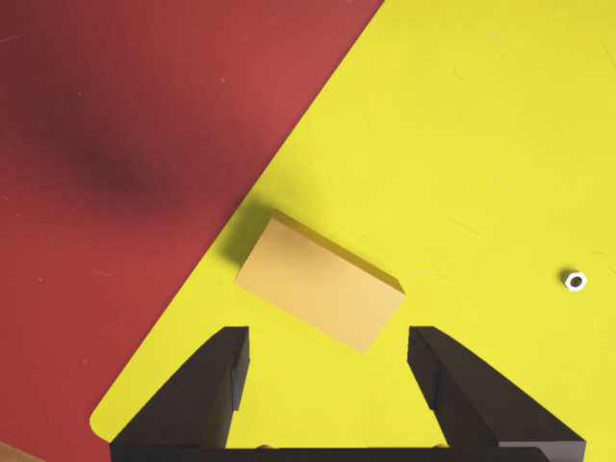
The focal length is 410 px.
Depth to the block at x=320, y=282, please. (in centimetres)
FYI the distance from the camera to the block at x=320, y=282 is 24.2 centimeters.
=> 24.2 cm
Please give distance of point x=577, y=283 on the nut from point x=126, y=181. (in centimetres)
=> approximately 29.3 cm
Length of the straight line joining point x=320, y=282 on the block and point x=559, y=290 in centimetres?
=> approximately 16.1 cm
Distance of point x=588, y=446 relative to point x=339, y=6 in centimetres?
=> approximately 34.9 cm
